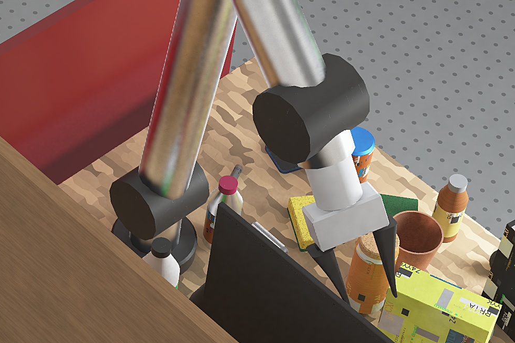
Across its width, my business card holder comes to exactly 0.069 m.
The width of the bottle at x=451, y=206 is 0.05 m.
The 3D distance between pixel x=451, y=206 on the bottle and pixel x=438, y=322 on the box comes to 0.32 m.
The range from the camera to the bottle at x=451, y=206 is 2.82 m.
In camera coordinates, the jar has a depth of 2.7 m.
